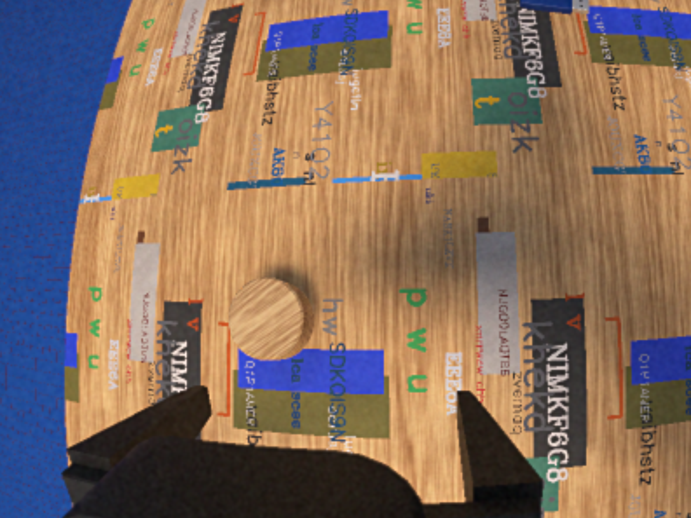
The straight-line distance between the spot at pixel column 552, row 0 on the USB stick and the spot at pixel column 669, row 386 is 25.6 centimetres.
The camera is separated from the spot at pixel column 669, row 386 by 21.6 centimetres.
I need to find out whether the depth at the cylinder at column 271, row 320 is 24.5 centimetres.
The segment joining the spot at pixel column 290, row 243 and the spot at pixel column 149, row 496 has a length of 22.6 centimetres.
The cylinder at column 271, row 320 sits 25.8 centimetres from the camera.
